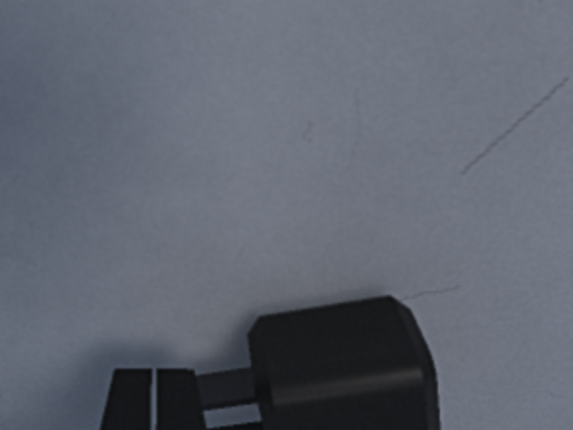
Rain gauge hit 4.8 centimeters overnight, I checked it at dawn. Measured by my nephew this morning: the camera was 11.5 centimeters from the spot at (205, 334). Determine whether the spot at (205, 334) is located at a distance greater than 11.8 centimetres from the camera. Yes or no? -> No
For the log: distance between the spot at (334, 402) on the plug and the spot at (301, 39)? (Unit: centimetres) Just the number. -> 5
